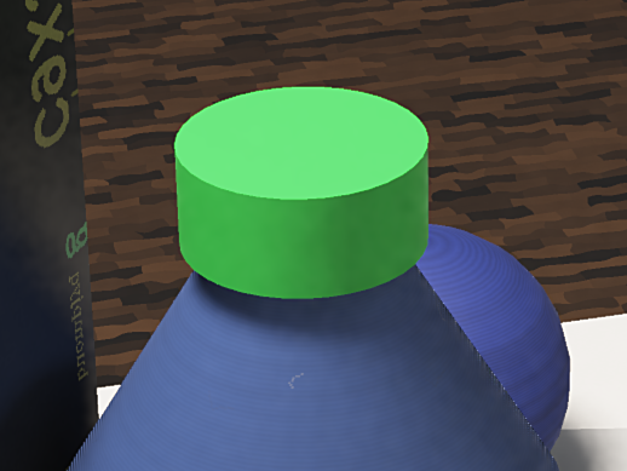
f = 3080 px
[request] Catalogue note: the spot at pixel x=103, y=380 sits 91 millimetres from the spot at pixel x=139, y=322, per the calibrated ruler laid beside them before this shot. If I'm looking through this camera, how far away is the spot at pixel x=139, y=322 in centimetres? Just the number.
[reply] 240.5
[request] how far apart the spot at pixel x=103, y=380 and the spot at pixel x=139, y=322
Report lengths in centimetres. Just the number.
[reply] 9.1
